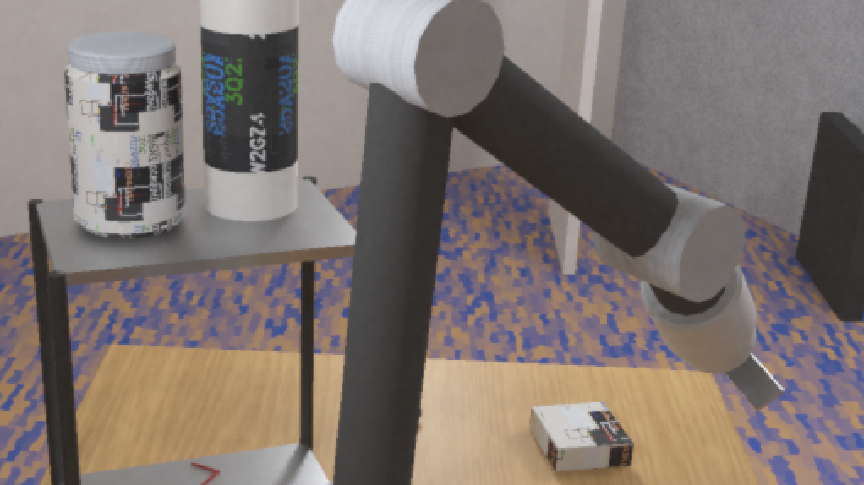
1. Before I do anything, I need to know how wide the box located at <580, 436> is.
About 84 millimetres
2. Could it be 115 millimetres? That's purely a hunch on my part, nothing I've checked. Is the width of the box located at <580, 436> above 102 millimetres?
No
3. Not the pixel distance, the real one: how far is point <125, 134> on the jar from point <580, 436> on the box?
About 536 millimetres
